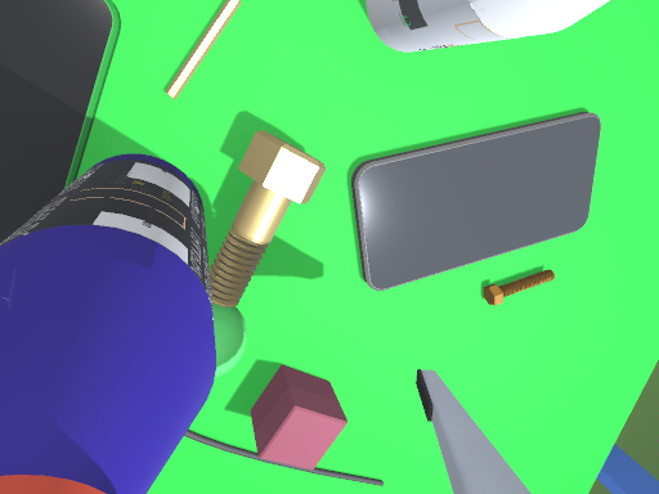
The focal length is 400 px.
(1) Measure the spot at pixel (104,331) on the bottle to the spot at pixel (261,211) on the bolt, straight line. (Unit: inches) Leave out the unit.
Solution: 4.4
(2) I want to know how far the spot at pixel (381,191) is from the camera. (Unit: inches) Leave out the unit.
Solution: 8.1
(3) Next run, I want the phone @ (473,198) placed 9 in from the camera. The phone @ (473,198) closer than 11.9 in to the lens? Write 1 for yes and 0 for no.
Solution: 1
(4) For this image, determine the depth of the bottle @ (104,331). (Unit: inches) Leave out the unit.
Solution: 2.6
